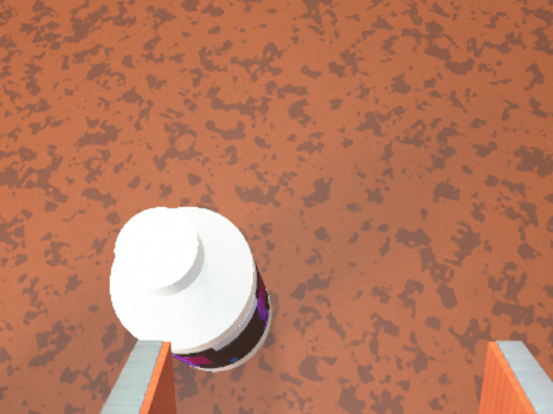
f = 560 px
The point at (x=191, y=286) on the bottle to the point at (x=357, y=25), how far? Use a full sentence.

A straight line from the point at (x=191, y=286) on the bottle to the point at (x=357, y=25) would be 25 centimeters long.

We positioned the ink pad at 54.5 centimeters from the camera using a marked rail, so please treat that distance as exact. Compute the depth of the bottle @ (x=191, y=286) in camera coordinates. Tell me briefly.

The camera is separated from the bottle @ (x=191, y=286) by 21.3 centimeters.

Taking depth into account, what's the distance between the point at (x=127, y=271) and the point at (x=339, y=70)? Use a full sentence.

The Euclidean distance from the point at (x=127, y=271) to the point at (x=339, y=70) measures 22.9 centimeters.

